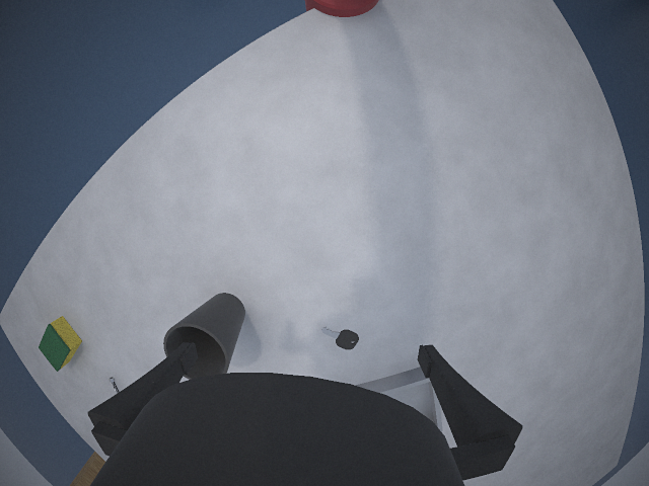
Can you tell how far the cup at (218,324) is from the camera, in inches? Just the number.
10.1
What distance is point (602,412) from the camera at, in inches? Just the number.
15.7
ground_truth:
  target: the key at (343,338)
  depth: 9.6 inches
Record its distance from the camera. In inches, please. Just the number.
9.6
